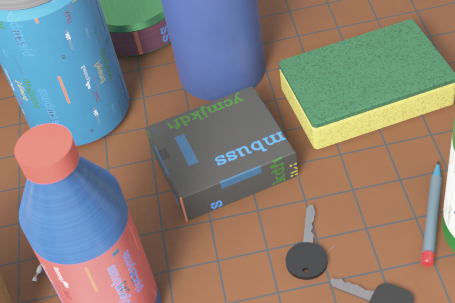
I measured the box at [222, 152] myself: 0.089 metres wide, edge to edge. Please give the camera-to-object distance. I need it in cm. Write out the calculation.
Actual span = 8.9 cm, as given
Endpoints: (164, 175), (279, 127)
Span in pixels = sqrt((279 - 164)**2 + (175 - 127)**2) = 125 px
Focal length ~ 810 px
Distance = focal length * actual span / span in pixels = 810 * 8.9 / 125 = 57.7 cm
